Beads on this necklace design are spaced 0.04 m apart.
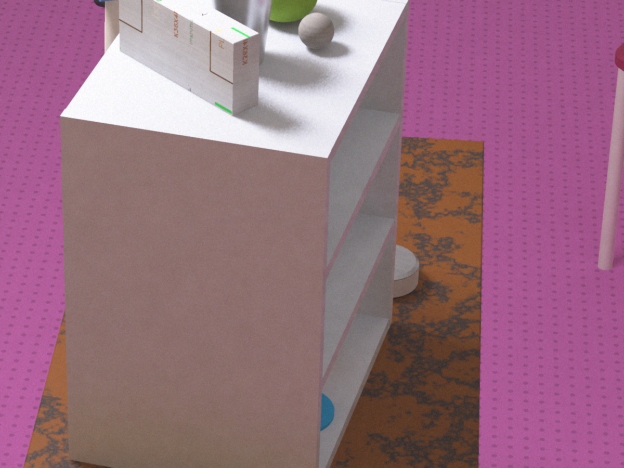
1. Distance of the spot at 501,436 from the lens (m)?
4.52
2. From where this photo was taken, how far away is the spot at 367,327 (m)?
3.19
